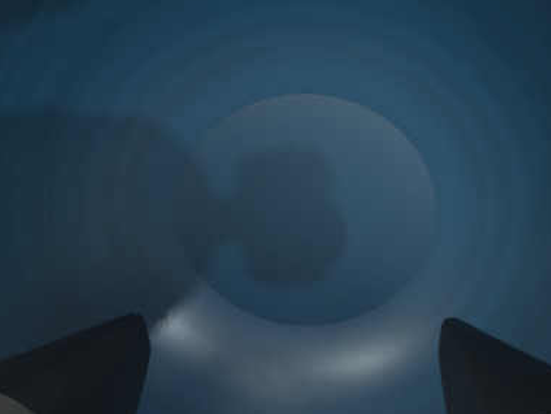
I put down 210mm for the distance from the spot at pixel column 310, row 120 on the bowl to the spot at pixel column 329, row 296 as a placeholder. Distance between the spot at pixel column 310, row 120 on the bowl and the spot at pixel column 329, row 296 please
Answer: 54mm
